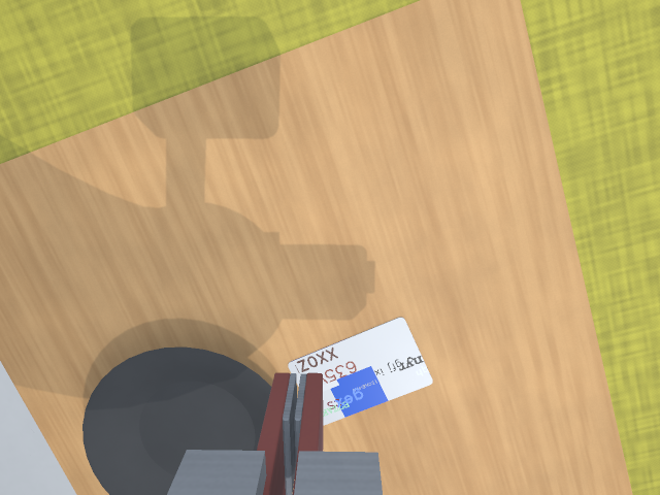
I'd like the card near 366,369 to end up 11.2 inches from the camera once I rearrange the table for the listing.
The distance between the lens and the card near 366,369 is 12 inches.
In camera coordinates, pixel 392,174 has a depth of 10.7 inches.
